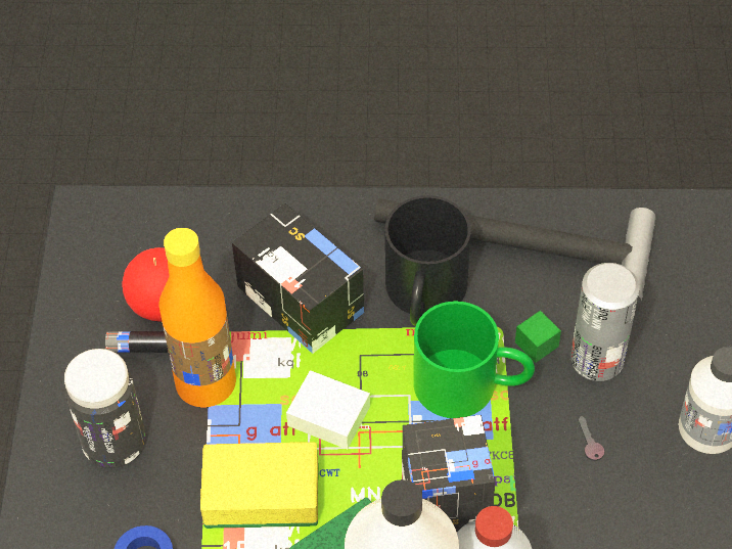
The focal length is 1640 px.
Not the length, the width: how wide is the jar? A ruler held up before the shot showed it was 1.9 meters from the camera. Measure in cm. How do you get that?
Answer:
Distance from the camera = 190.0 cm, as given
Endpoints: (72, 418), (136, 398)
Size in pixels = sqrt((136 - 72)**2 + (418 - 398)**2) = 67 px
True size = distance from the camera * size in pixels / focal length = 190.0 * 67 / 1640 = 7.8 cm
